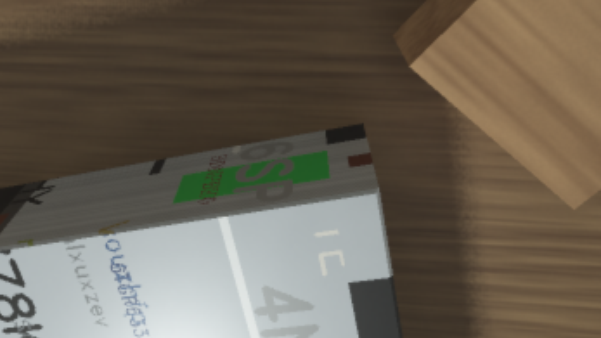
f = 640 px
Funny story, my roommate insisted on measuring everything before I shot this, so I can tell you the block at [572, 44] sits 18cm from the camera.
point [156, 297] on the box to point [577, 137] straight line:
13cm
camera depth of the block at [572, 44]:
18cm
